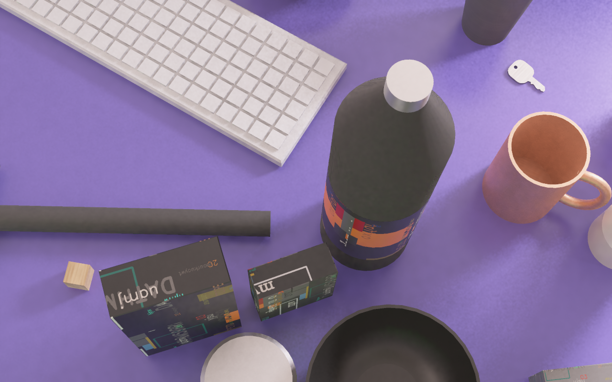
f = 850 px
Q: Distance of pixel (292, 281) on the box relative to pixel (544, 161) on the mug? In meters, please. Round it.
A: 0.3 metres
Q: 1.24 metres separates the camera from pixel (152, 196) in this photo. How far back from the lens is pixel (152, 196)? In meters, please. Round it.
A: 1.24 metres
